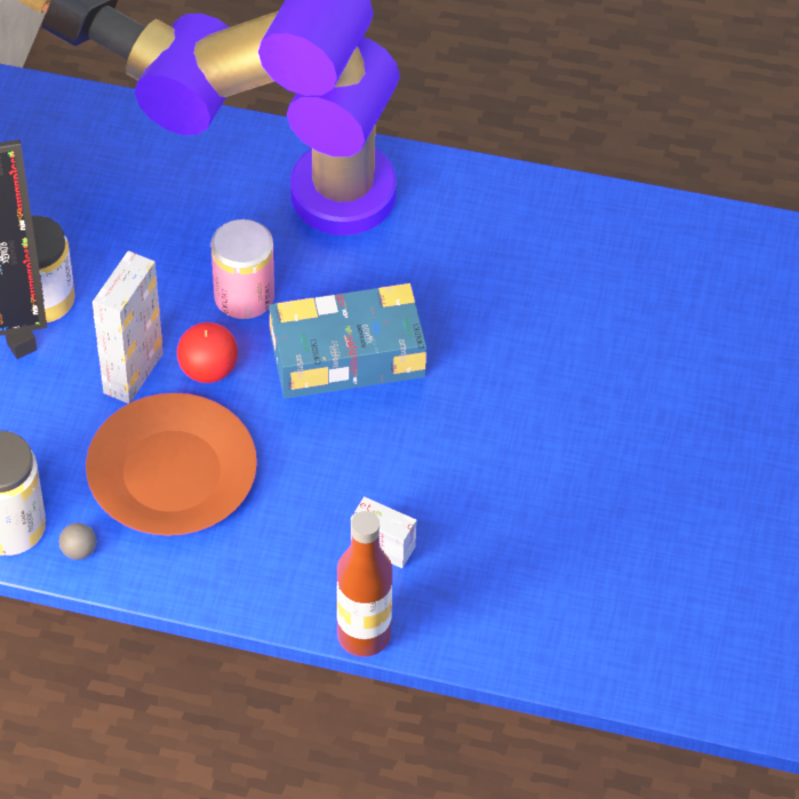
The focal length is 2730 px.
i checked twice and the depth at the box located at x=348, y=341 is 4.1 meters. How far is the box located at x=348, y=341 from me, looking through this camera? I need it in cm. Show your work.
Distance from the camera = 410.0 cm (as stated)
So the depth is 410.0 cm.
